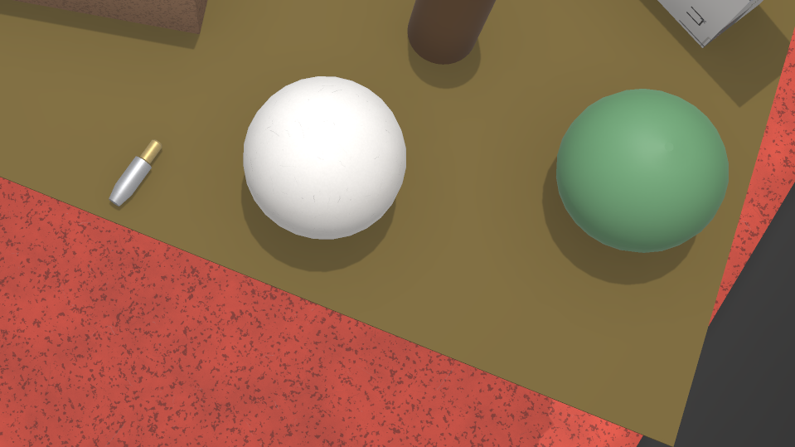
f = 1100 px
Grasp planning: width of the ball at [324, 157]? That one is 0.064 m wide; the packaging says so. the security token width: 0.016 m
No need to estimate: it's 0.064 m.
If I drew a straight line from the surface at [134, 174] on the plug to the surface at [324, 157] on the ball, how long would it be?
I get 0.098 m.
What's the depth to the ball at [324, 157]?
The depth is 0.419 m.
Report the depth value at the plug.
0.477 m.
